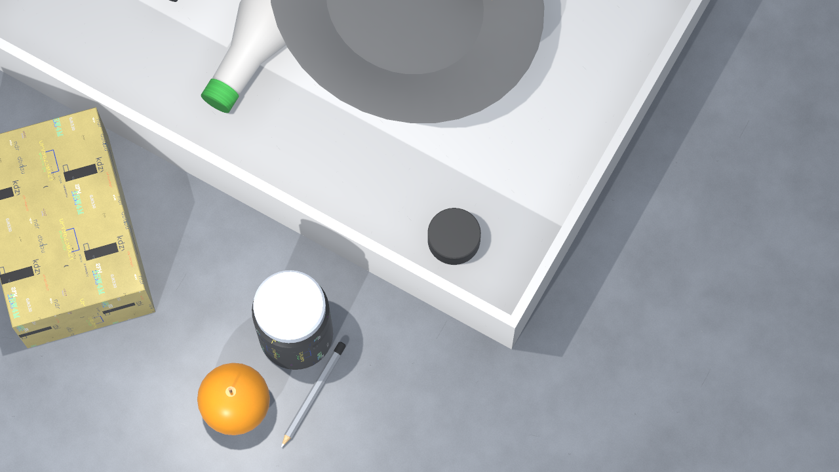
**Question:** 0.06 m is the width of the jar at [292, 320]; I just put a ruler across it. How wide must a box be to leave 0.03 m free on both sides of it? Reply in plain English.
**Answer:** Going by the figure you gave, it's 0.12 m.

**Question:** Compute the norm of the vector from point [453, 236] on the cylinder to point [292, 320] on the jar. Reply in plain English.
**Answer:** I get 0.18 m.

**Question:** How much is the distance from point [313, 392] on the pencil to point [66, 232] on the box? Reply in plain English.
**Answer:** It comes to 0.24 m.

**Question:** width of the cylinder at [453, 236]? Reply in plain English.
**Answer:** 0.04 m

